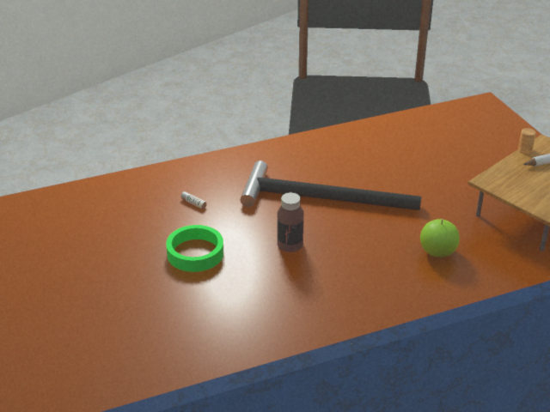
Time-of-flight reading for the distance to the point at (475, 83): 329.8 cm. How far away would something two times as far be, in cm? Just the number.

659.6

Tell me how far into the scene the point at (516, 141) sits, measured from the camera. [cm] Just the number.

150

